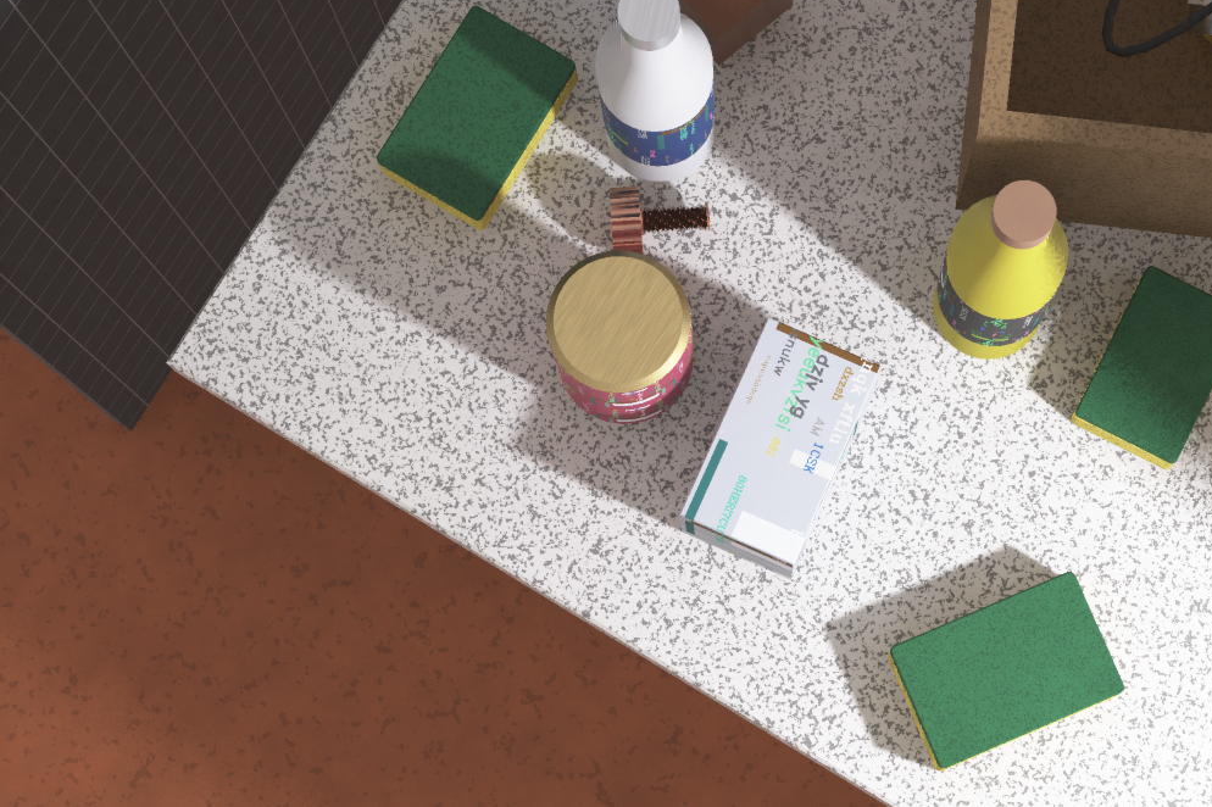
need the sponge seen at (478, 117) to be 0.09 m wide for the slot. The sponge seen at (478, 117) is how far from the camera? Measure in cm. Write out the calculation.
True size ≈ 7.1 cm
Endpoints: (423, 83), (533, 151)
Apparent size = √((533 − 423)² + (151 − 83)²) = 129 px
Focal length ≈ 3170 px
Distance = focal length × true size / apparent size = 3170 × 7.1 / 129 = 174.5 cm
